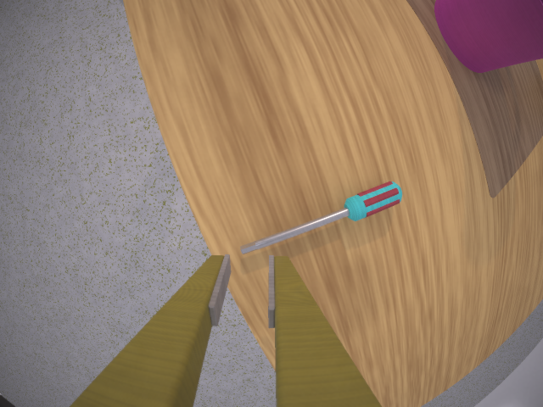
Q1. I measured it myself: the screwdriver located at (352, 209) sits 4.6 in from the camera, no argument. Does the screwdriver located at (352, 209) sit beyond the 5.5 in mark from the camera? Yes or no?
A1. No

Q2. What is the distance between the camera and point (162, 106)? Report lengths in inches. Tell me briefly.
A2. Depth: 4.3 in.

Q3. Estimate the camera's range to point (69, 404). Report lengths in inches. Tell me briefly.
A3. It's 37.2 in away.

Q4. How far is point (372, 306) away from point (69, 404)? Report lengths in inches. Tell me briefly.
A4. Straight line: 84.8 in.

